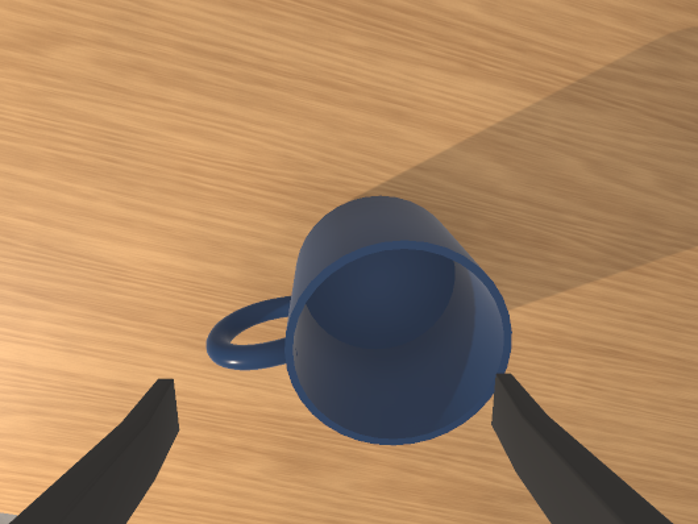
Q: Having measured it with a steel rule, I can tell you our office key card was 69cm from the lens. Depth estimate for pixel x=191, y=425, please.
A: Depth: 28.8cm.
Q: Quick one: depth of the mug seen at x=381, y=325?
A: Roughly 27cm from the viewpoint.
